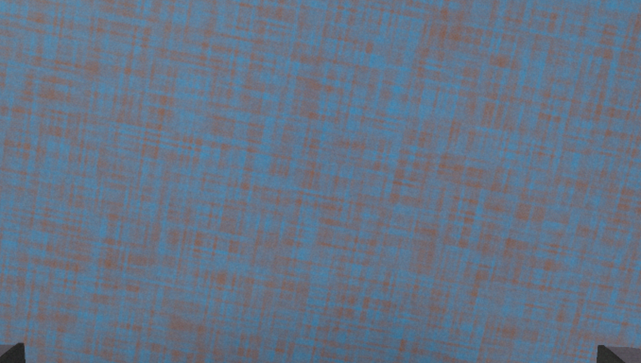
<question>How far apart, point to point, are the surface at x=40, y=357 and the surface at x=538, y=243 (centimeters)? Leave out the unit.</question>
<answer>11.8</answer>
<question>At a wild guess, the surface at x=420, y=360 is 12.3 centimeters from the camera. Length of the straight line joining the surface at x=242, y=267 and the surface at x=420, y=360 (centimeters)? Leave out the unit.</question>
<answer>4.7</answer>
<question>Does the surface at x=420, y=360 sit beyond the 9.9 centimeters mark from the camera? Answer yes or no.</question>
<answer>Yes</answer>
